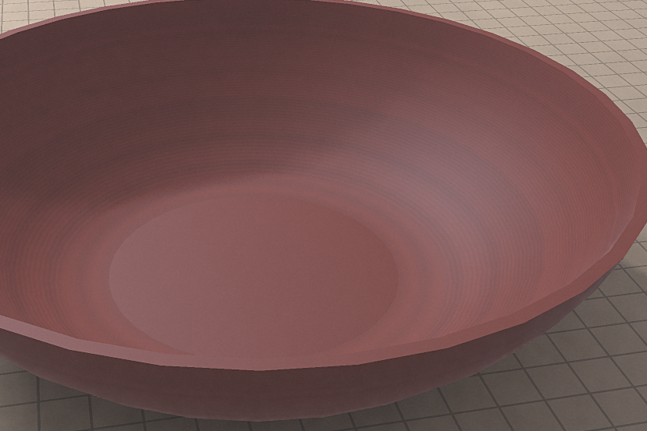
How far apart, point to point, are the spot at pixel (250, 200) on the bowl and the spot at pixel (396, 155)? 1.8in
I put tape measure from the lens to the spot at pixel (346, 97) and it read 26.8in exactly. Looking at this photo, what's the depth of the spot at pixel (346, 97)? 26.8in
